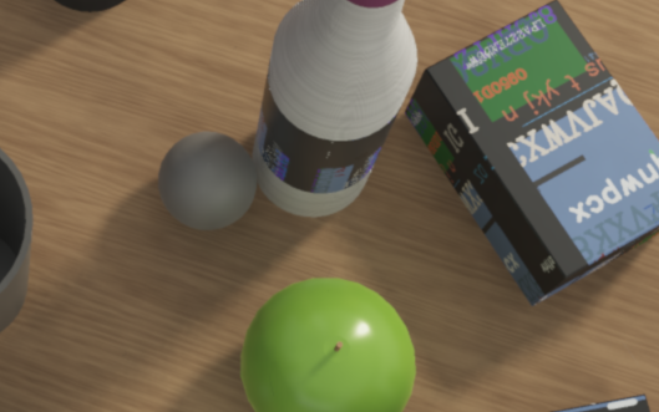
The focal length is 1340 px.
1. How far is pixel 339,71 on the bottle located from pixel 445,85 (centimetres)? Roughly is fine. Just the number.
13
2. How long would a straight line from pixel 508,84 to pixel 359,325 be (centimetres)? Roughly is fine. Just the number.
14
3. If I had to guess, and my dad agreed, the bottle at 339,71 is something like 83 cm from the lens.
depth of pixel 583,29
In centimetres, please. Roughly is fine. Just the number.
73
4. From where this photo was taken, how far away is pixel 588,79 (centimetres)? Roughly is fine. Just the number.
65
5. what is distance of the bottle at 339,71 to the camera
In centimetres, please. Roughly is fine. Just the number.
53
